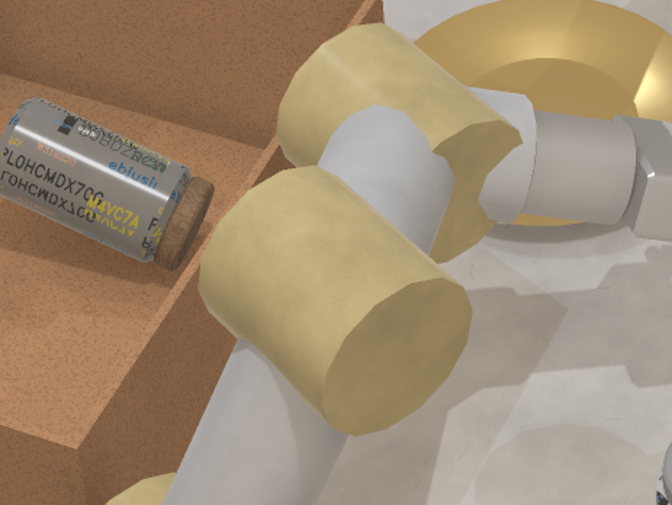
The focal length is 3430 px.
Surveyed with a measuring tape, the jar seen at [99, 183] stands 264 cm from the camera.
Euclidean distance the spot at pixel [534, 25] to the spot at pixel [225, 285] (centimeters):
71
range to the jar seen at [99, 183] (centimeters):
264
